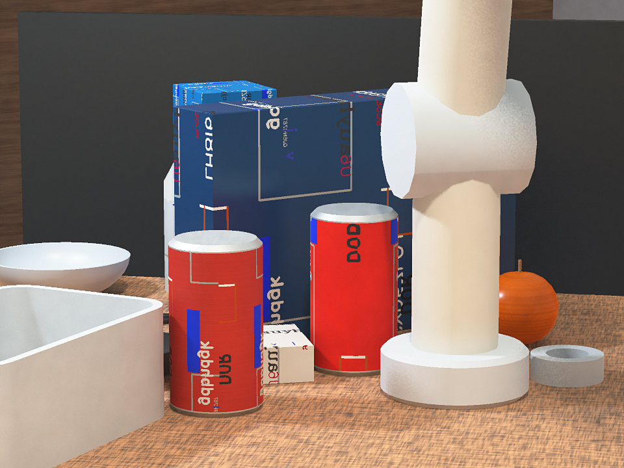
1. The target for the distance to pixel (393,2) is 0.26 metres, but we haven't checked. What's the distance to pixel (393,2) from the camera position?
about 5.22 metres
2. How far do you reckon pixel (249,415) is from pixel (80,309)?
about 0.14 metres
